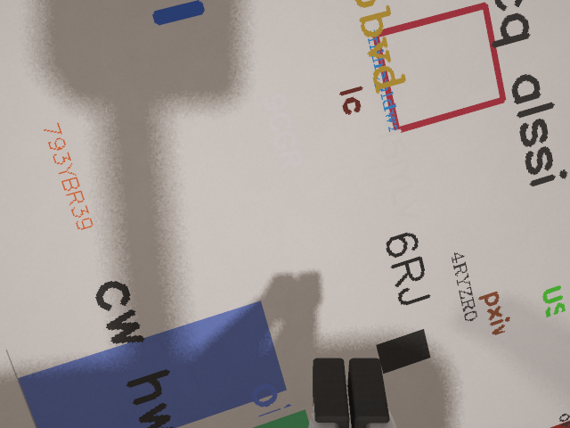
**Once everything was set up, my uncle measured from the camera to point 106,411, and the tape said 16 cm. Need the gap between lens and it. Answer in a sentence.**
The distance from the camera to point 106,411 is 16 cm.

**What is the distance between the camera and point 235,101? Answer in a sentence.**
The distance from the camera to point 235,101 is 15.4 cm.

